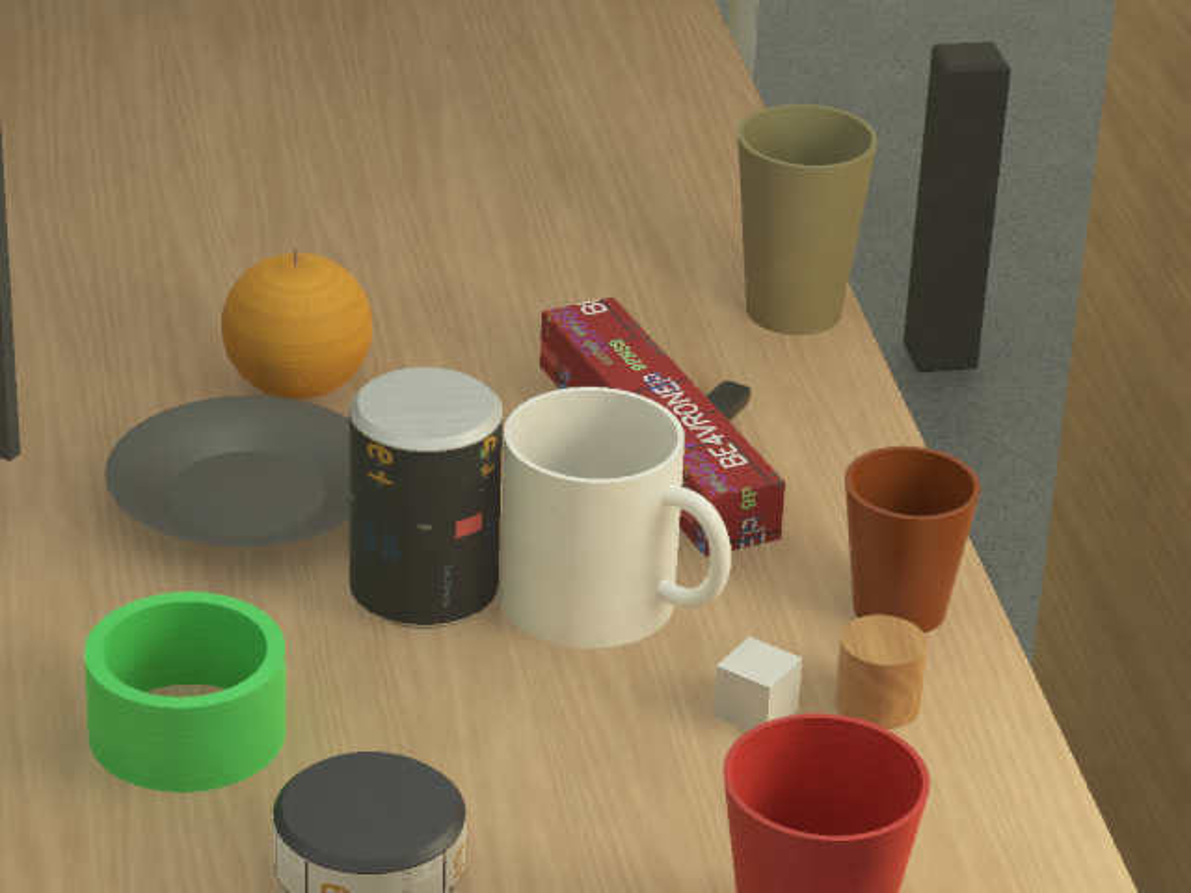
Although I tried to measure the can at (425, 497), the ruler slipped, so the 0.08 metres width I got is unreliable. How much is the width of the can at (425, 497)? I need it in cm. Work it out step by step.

Depth ≈ 168.9 cm
Edges: (350, 497), (499, 497)
Size in the image = 499 - 350 = 149 px
Focal length ≈ 3490 px
Actual size = depth · size in the image / focal length = 168.9 · 149 / 3490 = 7.2 cm
